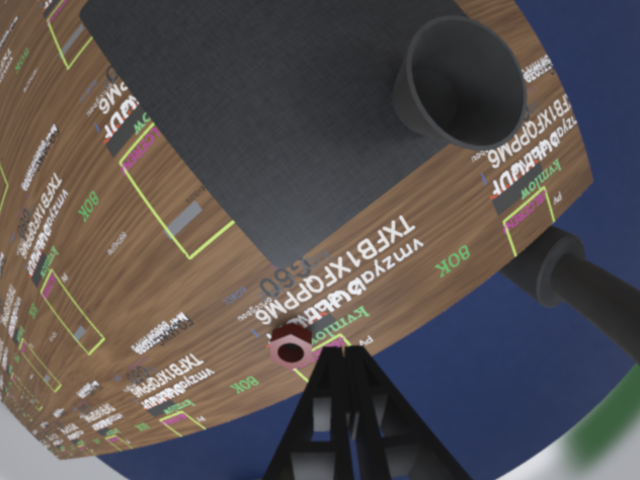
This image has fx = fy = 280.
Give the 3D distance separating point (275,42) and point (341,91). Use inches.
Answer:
2.7 inches
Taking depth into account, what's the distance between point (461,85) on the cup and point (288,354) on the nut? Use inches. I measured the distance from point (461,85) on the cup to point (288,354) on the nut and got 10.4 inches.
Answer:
10.4 inches
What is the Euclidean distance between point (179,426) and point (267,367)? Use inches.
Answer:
7.9 inches
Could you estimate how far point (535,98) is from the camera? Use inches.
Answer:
6.9 inches
